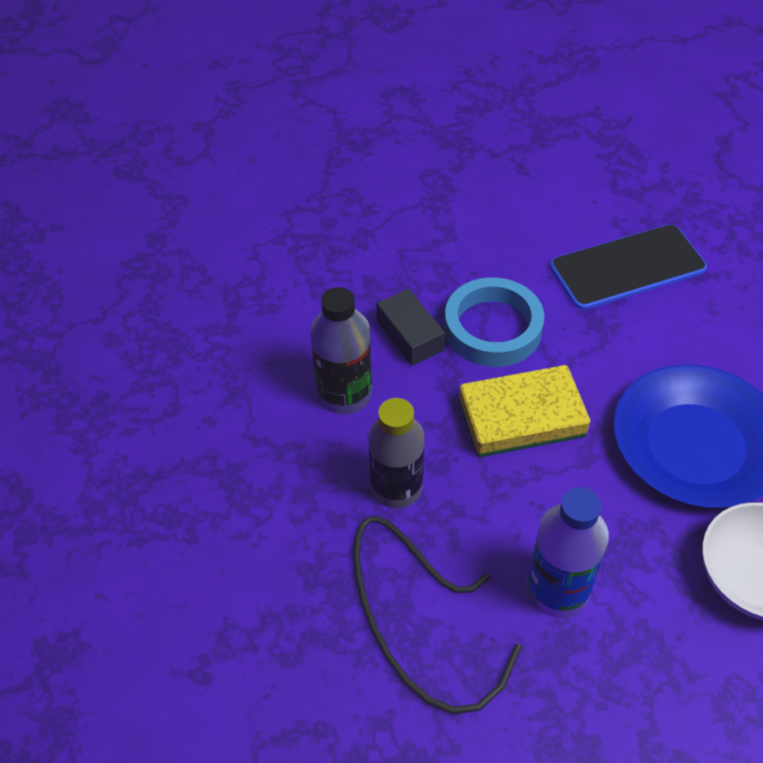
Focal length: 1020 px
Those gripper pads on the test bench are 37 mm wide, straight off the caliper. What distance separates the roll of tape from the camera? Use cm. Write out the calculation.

True size ≈ 10.1 cm
Edges: (445, 322), (543, 322)
Size in pixels = 543 − 445 = 98 px
Distance = focal length × true size ÷ size in pixels = 1020 × 10.1 ÷ 98 = 105.1 cm
